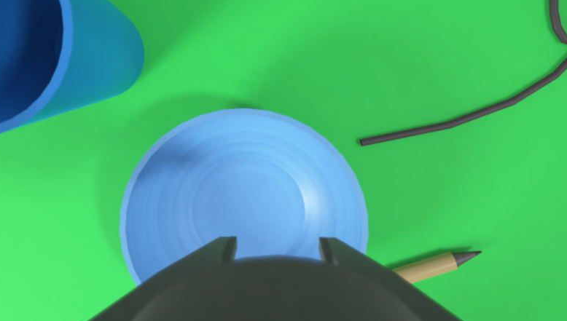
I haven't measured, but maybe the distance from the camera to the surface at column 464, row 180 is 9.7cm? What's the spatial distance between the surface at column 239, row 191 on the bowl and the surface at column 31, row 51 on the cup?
~13.4cm

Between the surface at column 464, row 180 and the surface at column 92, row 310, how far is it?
~24.8cm

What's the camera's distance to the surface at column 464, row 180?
~24.9cm

